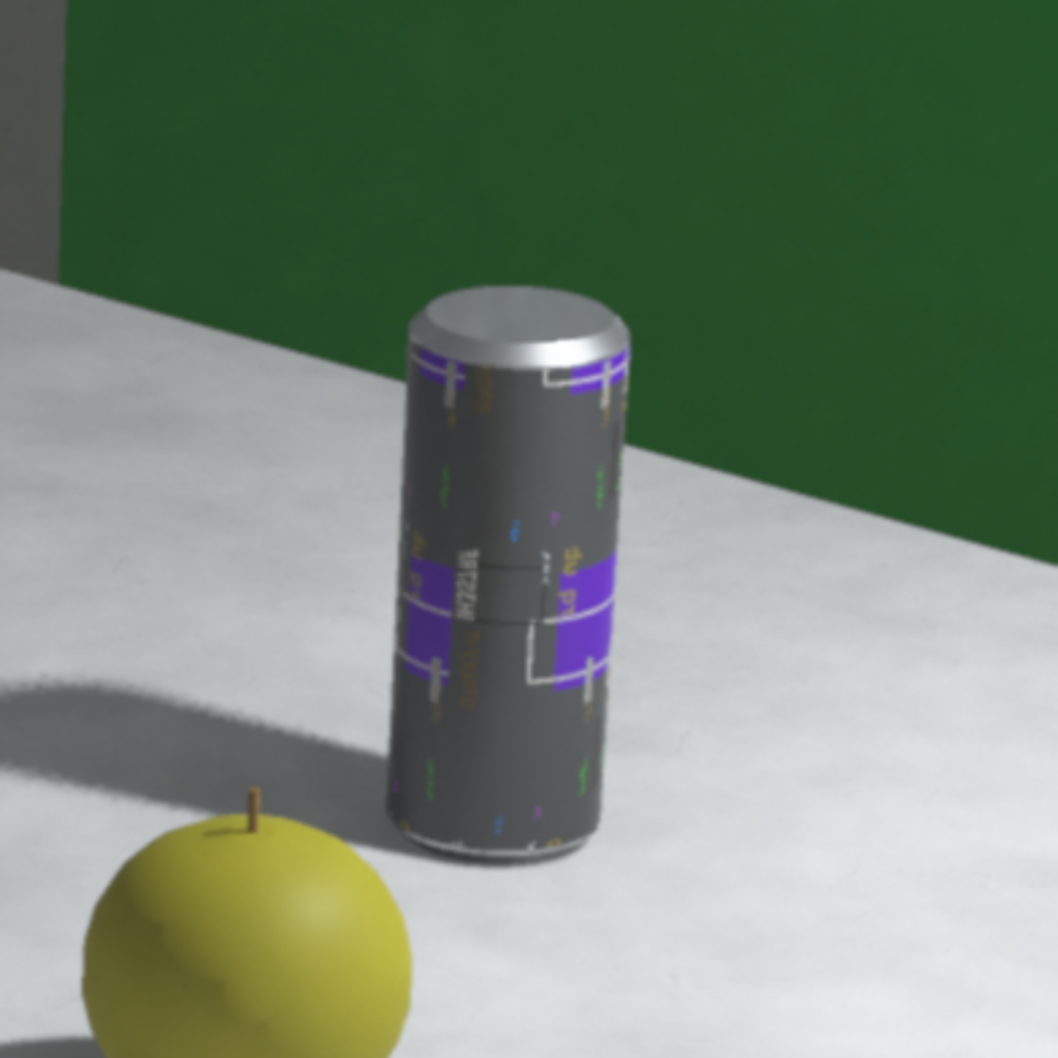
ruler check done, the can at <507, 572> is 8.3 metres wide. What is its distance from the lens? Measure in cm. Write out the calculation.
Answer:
8.3 metres can't be right, so I'll go by the picture.
Real size ≈ 5.2 cm
Endpoints: (400, 568), (613, 581)
Apparent size = sqrt((613 - 400)^2 + (581 - 568)^2) = 213 px
Focal length ≈ 7030 px
Distance = focal length * real size / apparent size = 7030 * 5.2 / 213 = 171.6 cm
